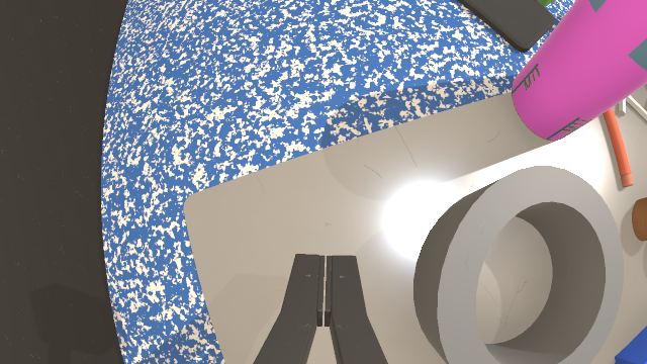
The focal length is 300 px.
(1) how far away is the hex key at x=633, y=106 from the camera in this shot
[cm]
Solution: About 14.8 cm.
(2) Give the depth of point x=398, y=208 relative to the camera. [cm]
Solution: About 15.7 cm.
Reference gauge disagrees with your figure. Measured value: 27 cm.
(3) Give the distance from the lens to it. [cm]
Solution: 27 cm.
